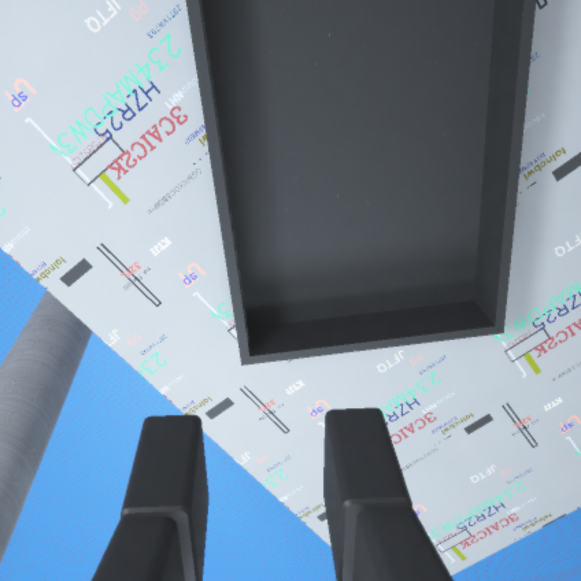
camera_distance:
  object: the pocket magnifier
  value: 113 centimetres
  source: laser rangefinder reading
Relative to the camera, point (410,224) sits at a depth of 42 centimetres.
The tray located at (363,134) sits 39 centimetres from the camera.
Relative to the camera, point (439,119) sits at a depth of 39 centimetres.
